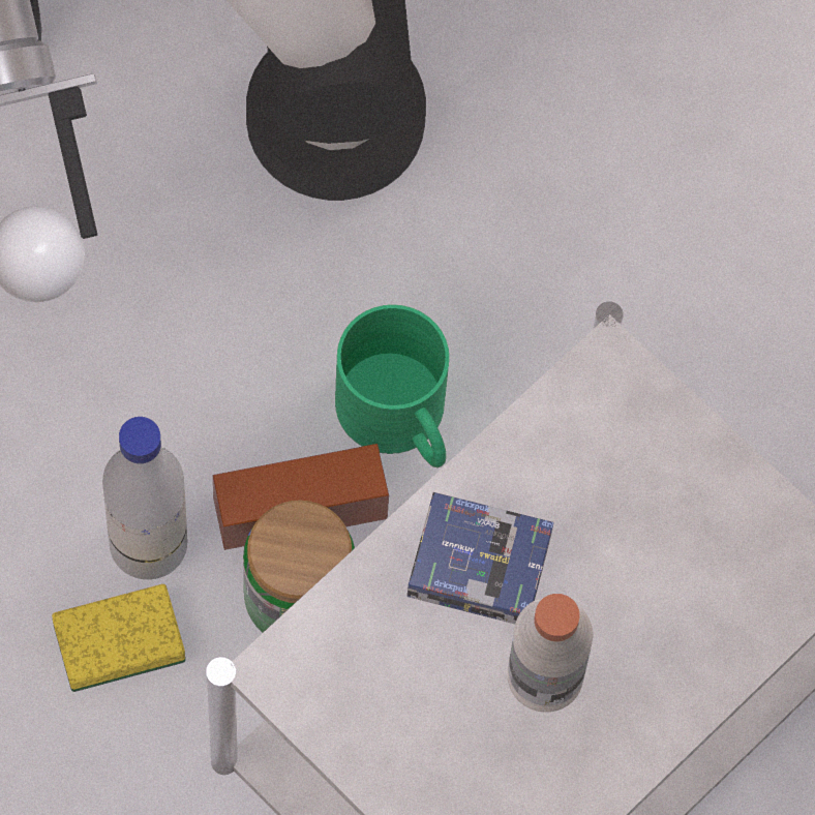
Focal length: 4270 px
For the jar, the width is 0.09 meters.
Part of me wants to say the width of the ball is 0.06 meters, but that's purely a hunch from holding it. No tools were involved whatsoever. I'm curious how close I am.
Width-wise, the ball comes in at 0.07 meters.
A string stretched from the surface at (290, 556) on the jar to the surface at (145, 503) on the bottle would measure 0.12 meters.
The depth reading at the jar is 3.14 meters.
